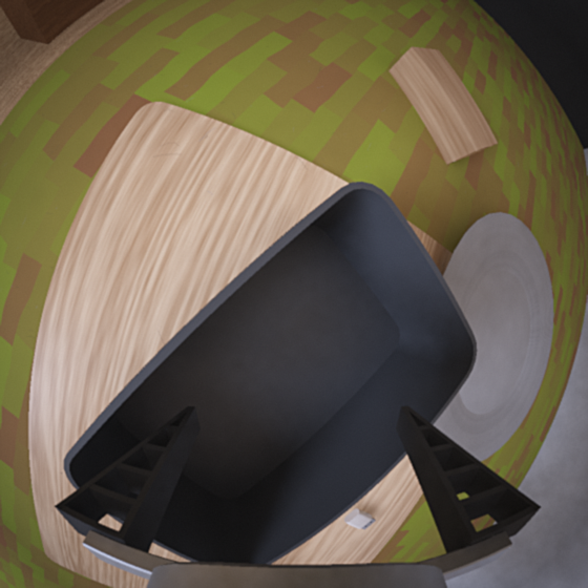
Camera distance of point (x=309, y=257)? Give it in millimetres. It's about 155 millimetres away.
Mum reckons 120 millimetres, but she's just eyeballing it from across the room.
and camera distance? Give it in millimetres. Approximately 155 millimetres.
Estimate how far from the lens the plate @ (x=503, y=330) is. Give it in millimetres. I'd estimate 209 millimetres.
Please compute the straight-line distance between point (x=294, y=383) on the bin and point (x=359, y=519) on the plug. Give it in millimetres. It's about 148 millimetres.
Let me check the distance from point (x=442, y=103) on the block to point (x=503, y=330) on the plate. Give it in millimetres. It comes to 215 millimetres.
